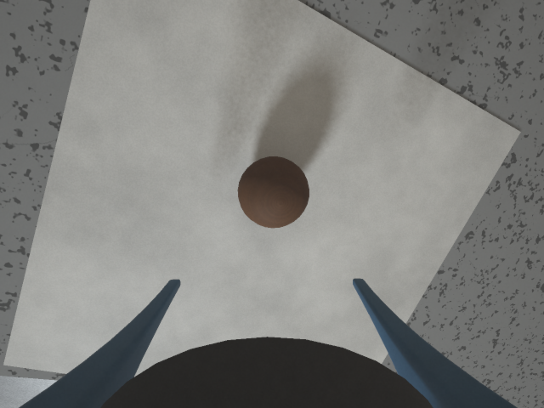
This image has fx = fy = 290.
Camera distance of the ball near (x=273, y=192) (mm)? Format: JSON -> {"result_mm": 142}
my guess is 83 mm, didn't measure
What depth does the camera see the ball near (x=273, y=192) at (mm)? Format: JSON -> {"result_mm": 142}
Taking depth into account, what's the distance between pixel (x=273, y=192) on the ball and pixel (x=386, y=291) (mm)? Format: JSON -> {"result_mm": 142}
